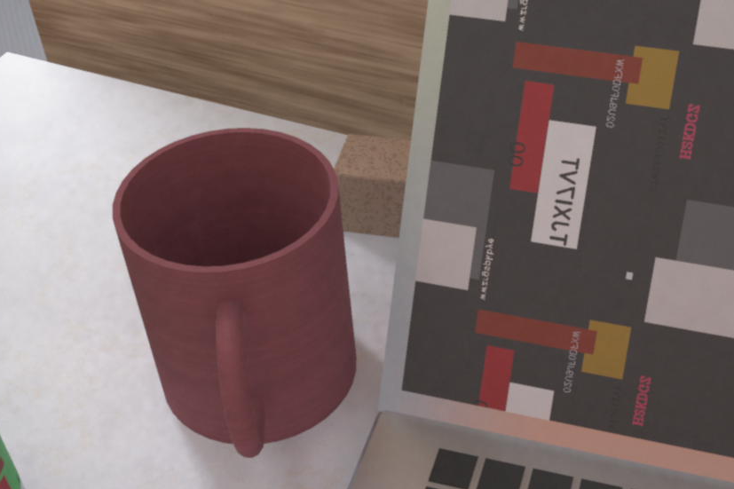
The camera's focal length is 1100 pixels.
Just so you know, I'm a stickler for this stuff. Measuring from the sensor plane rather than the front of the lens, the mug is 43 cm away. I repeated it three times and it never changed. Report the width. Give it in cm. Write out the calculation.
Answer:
Distance from the camera ≈ 43.0 cm, as given
Edges: (142, 320), (345, 259)
Apparent size = √((345 - 142)² + (320 - 259)²) = 212 px
Real size = distance from the camera × apparent size / focal length = 43.0 × 212 / 1100 = 8.3 cm
